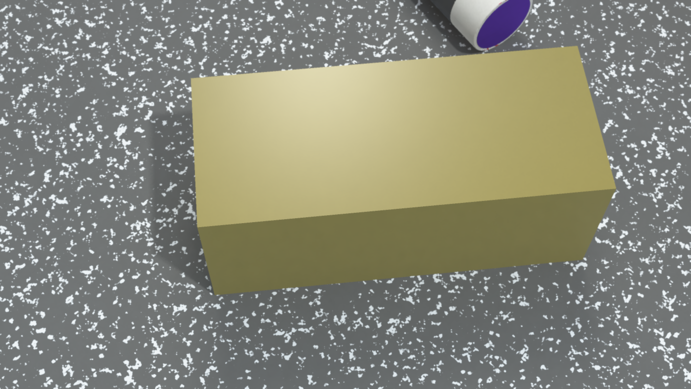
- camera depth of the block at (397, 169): 291 mm
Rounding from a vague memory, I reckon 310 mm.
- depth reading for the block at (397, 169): 291 mm
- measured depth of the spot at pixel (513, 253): 319 mm
